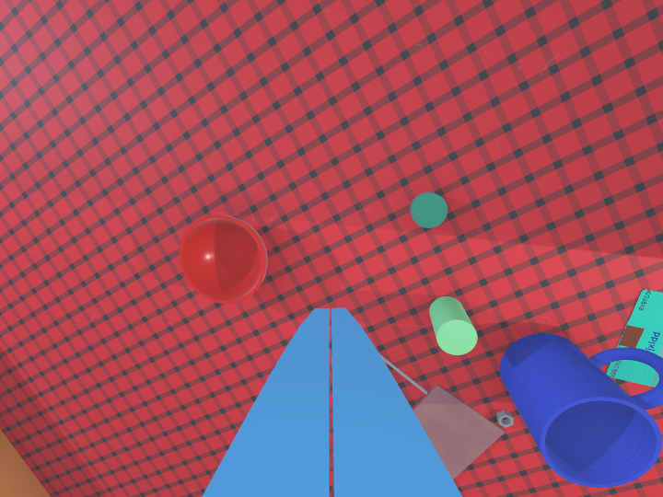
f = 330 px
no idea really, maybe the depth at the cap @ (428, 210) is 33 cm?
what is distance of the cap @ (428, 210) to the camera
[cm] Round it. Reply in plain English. The camera is 28 cm from the cap @ (428, 210).
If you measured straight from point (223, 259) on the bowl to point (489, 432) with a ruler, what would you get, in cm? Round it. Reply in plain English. Looks like 32 cm.
